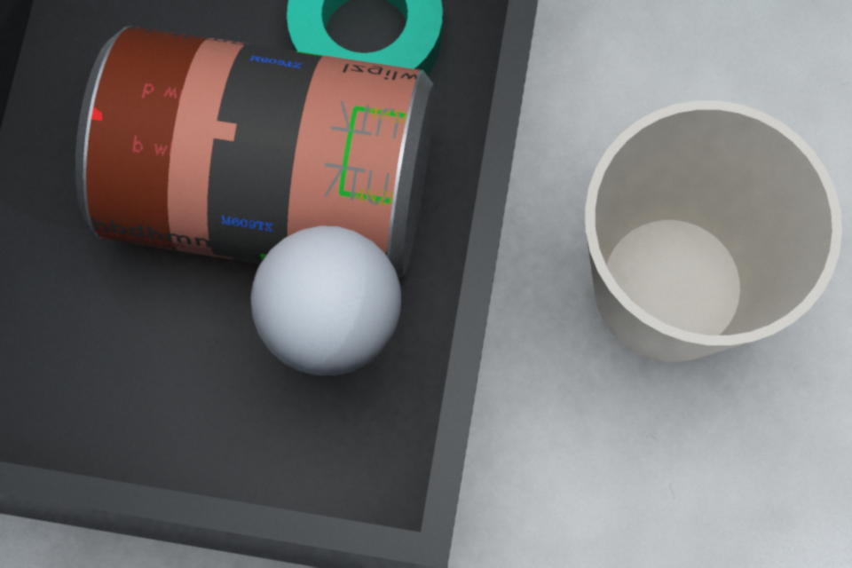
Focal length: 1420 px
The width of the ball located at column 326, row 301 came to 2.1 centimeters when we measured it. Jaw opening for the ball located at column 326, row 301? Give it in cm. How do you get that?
Physical span ≈ 2.1 cm, as given
So the width is 2.1 cm.
